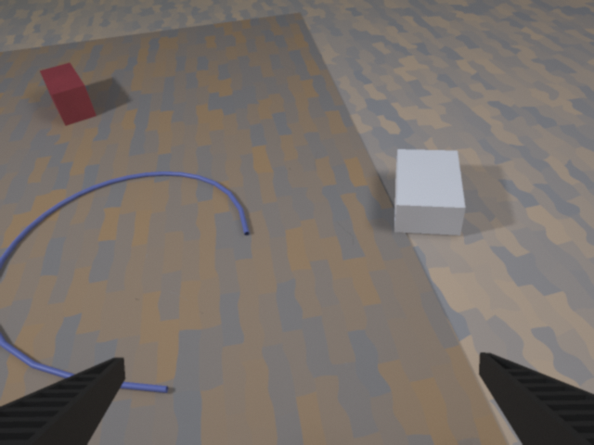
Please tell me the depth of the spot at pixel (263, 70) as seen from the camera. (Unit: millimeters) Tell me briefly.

It's roughly 473 mm from the lens.

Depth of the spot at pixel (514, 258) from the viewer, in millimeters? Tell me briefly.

It's 273 mm away.

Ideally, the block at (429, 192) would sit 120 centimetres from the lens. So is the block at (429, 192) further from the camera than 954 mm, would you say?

No

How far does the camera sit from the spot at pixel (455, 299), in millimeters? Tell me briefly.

254 mm, roughly.

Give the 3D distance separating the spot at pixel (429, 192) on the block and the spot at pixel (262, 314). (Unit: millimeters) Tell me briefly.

Around 116 mm, point to point.

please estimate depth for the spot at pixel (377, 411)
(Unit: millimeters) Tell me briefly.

212 mm, roughly.

